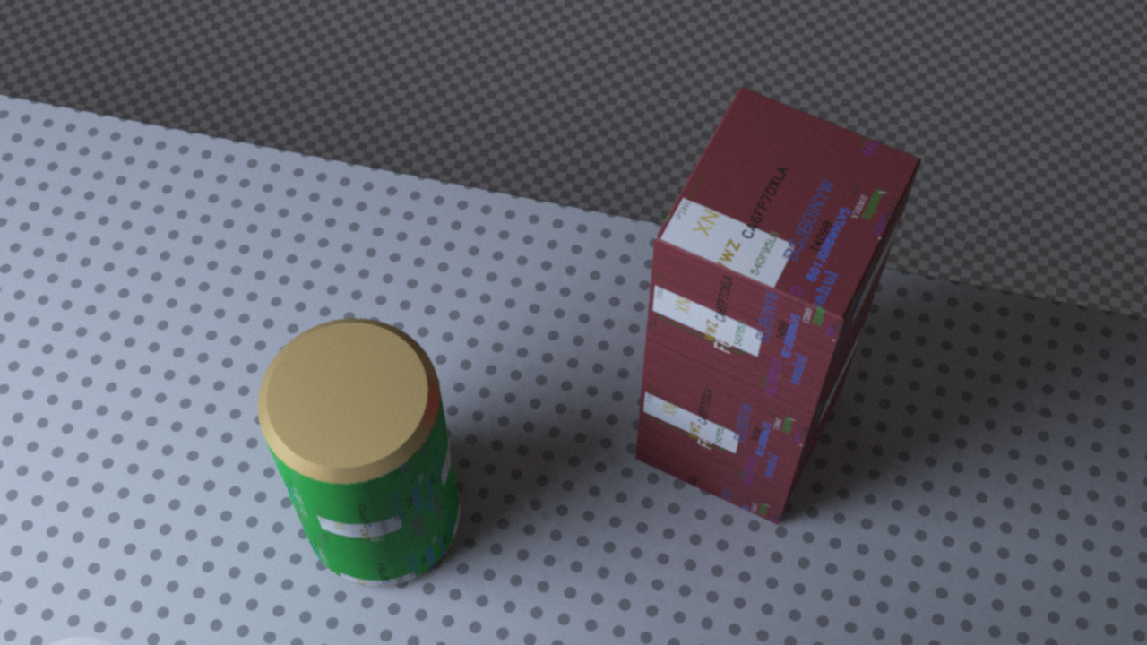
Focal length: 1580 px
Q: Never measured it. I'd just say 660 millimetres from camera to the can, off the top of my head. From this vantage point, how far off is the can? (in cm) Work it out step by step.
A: Physical size ≈ 6.4 cm
Edges: (285, 486), (444, 417)
Size in the image = √((444 − 285)² + (486 − 417)²) = 173 px
Distance from the camera = focal length × physical size / size in the image = 1580 × 6.4 / 173 = 58.5 cm
